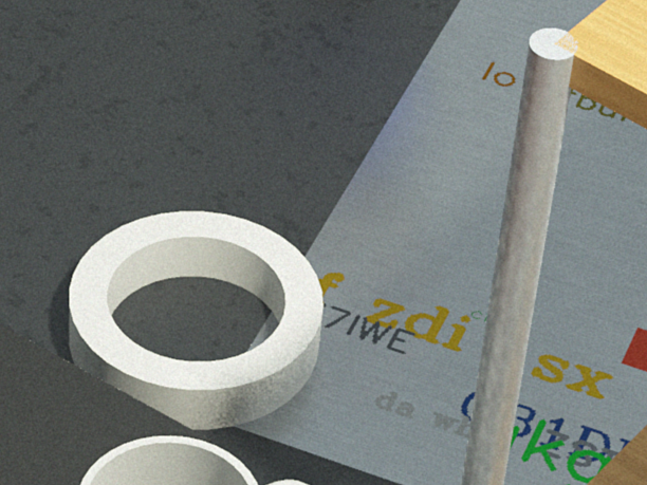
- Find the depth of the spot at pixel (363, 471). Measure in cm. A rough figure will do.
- approximately 117 cm
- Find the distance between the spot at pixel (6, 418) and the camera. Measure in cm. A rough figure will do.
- approximately 110 cm
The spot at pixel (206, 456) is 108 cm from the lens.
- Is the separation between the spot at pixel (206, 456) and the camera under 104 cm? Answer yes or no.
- no
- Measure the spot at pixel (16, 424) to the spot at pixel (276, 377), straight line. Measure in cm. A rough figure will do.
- approximately 13 cm
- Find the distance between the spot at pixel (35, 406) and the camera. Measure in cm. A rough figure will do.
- approximately 117 cm
